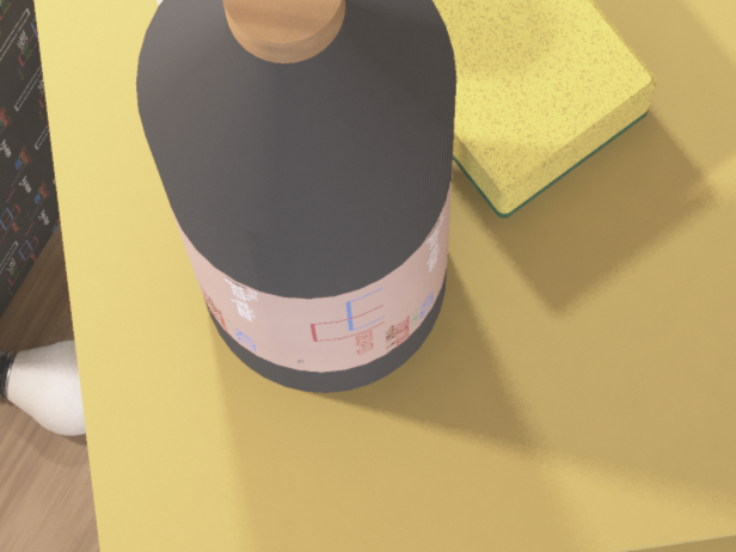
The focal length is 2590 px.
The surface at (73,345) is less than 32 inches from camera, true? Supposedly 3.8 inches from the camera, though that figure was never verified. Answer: no
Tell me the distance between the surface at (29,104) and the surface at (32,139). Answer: 1.5 inches
